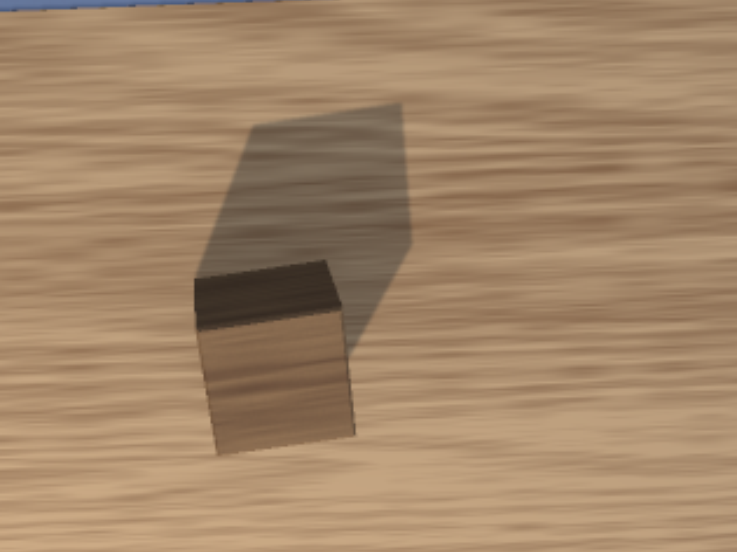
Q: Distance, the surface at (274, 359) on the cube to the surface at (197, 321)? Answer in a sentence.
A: It's about 0.017 m.
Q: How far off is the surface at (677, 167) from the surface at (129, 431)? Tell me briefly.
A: Roughly 0.134 m in a straight line.
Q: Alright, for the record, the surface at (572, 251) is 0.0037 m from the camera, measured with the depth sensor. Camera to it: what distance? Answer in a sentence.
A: 0.0037 m can't be right. It looks like about 0.243 m.
